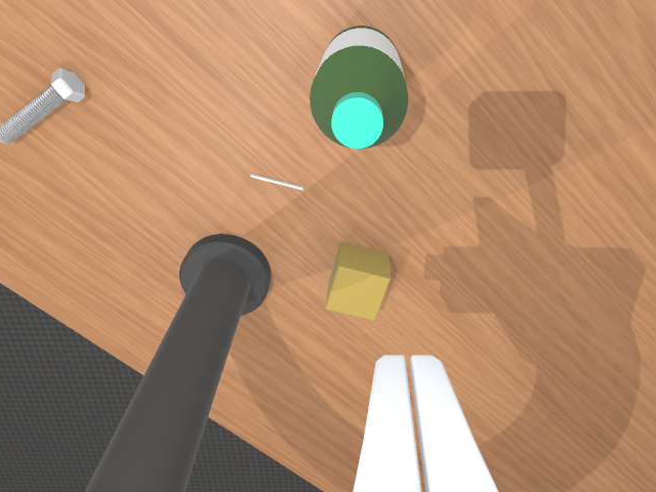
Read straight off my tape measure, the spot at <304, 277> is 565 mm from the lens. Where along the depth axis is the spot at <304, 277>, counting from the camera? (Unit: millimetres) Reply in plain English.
That's given as 565 mm.
